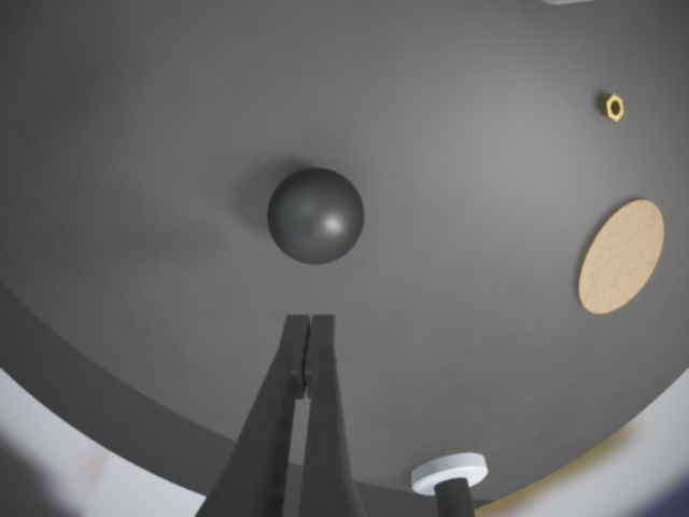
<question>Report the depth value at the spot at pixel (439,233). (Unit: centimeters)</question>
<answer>15.2</answer>
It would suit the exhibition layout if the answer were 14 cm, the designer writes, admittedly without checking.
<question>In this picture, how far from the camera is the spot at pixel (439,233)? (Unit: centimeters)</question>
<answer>15.2</answer>
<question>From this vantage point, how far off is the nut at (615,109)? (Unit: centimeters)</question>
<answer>10.9</answer>
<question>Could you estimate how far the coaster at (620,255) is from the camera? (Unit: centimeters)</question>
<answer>15.2</answer>
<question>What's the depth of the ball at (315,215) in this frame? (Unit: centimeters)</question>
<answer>10.7</answer>
